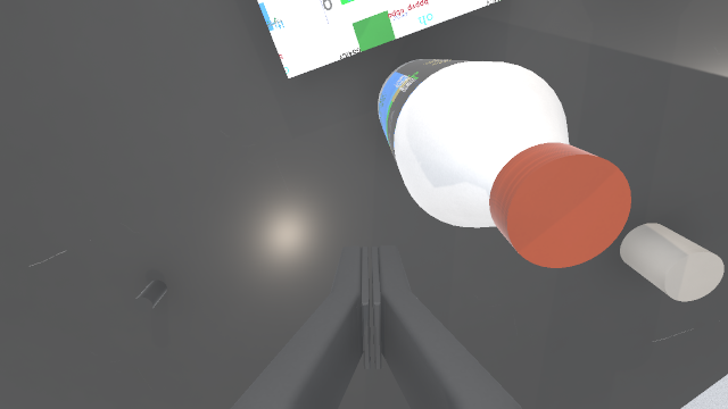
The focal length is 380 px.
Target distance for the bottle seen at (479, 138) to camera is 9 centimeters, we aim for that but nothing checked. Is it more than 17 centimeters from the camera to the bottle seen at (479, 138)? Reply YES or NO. NO
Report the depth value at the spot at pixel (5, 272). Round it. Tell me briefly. Depth: 34 centimeters.
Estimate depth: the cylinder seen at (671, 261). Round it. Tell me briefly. 29 centimeters.
